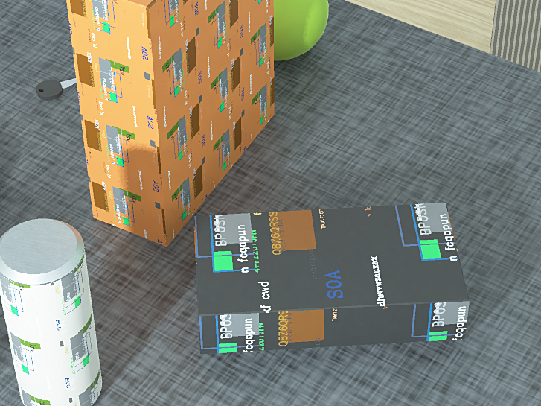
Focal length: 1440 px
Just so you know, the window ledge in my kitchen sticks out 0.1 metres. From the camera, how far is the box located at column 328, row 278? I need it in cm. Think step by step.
True size ≈ 9.7 cm
Opposite edges: (328, 208), (335, 345)
Apparent size = √((335 - 328)² + (345 - 208)²) = 137 px
Depth = focal length × true size / apparent size = 1440 × 9.7 / 137 = 102.0 cm
